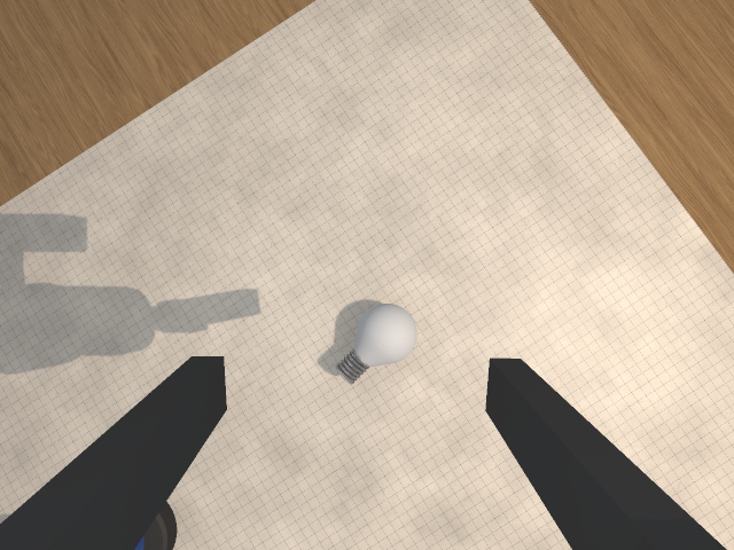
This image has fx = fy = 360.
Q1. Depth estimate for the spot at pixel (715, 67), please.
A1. approximately 104.4 cm

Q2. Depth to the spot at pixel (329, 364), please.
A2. approximately 39.3 cm

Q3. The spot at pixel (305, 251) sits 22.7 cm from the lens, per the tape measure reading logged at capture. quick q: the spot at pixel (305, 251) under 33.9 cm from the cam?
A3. yes

